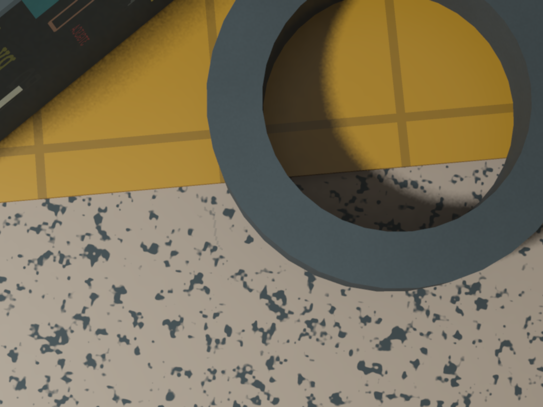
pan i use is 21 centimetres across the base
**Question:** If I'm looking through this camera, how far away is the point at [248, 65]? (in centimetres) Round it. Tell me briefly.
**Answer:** 31 centimetres, roughly.

